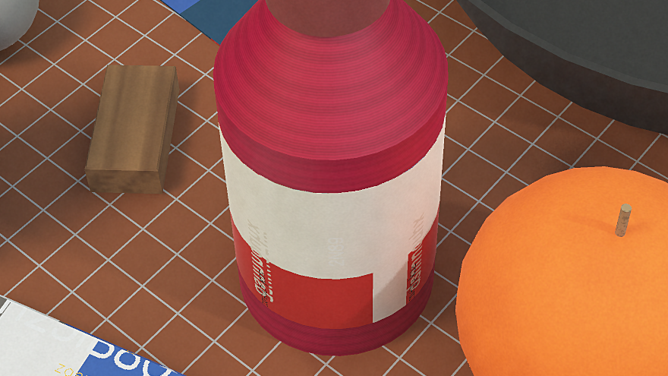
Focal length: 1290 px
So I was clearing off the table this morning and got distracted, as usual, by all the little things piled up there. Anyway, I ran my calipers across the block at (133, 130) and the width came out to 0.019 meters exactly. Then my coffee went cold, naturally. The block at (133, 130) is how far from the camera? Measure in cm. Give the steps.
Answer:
Real span = 1.9 cm (as stated)
Edge pixels: (95, 122), (171, 135)
Apparent span = sqrt((171 - 95)^2 + (135 - 122)^2) = 77 px
Depth = focal length * real span / apparent span = 1290 * 1.9 / 77 = 31.8 cm
